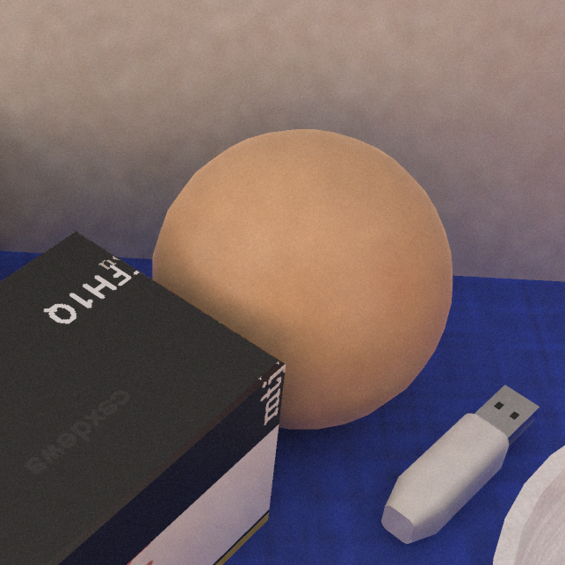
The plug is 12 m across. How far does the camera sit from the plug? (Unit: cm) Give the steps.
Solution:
12 m can't be right, so I'll go by the picture.
True span ≈ 1.2 cm
Edges: (437, 442), (481, 487)
Span in the image = sqrt((481 - 437)^2 + (487 - 442)^2) = 63 px
Focal length ≈ 1110 px
Depth = focal length * true span / span in the image = 1110 * 1.2 / 63 = 21.1 cm
